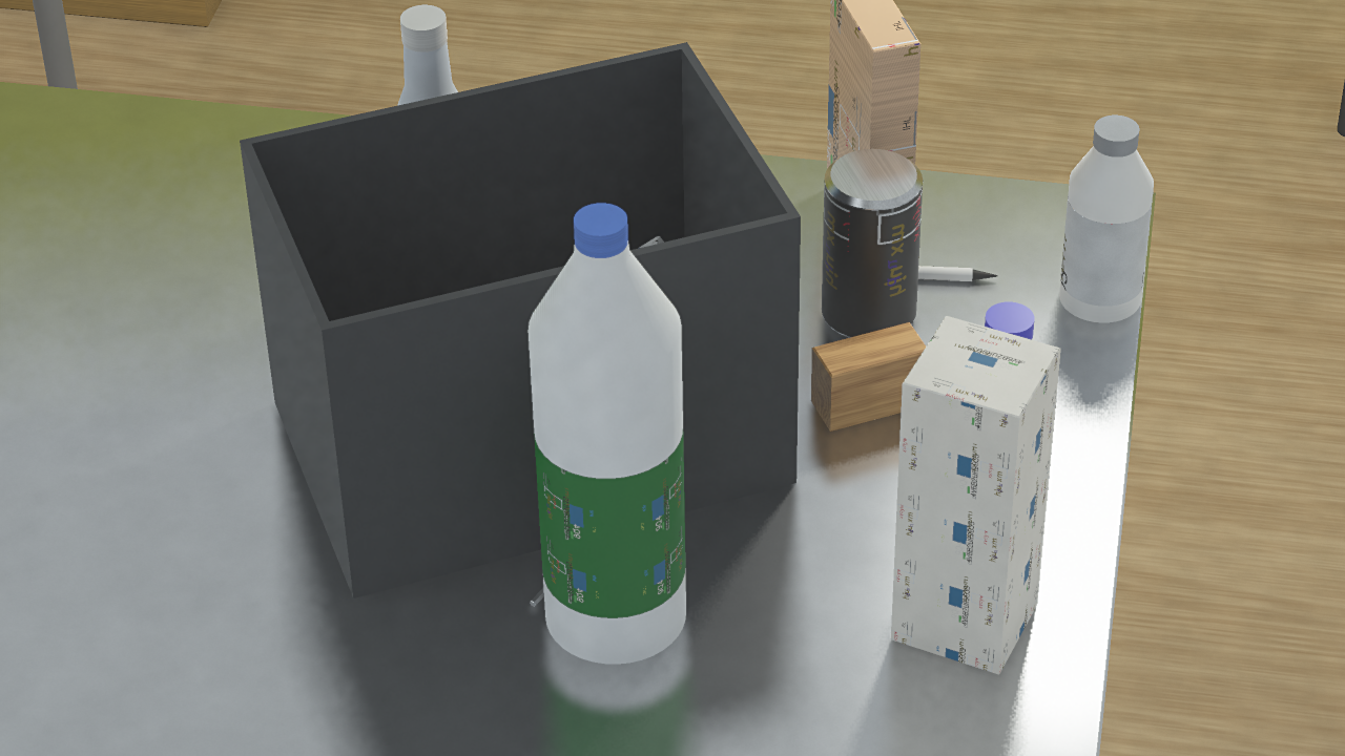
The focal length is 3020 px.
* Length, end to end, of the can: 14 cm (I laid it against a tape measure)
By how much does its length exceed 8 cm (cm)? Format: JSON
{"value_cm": 6}
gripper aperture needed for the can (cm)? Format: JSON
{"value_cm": 7}
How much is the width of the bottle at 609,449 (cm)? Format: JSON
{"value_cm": 9}
